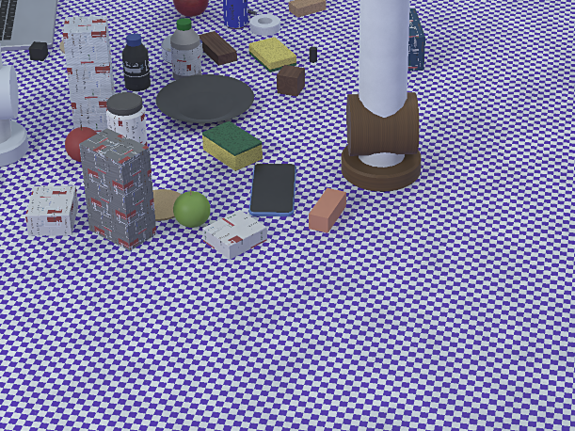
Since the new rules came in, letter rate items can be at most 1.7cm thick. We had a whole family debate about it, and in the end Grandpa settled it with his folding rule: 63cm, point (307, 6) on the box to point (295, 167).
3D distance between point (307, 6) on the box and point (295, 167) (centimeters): 63
